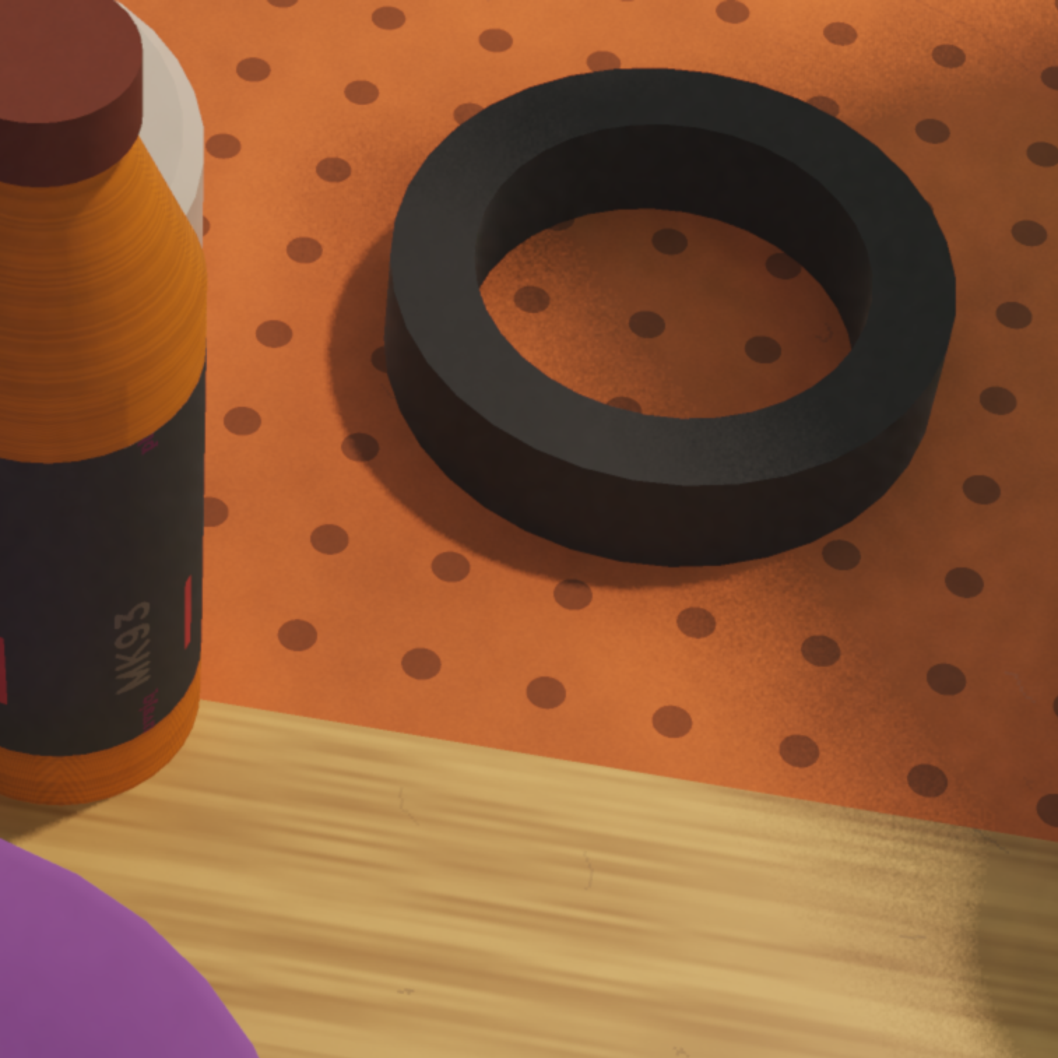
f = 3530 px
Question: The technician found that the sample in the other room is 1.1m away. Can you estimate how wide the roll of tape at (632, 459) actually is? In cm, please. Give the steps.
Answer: Distance ≈ 66.3 cm
Opposite edges: (388, 288), (948, 346)
Span in the image = √((948 − 388)² + (346 − 288)²) = 563 px
Actual span = distance × span in the image ÷ focal length = 66.3 × 563 ÷ 3530 = 10.6 cm
